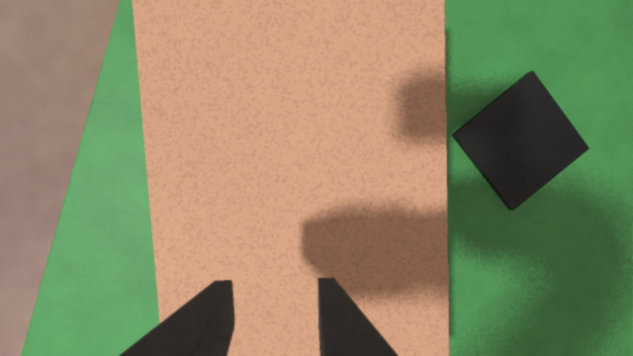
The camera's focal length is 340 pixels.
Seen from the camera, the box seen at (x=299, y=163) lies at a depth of 16 centimetres.
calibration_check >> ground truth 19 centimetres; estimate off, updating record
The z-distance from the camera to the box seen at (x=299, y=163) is 19 centimetres.
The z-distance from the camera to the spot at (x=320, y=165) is 19 centimetres.
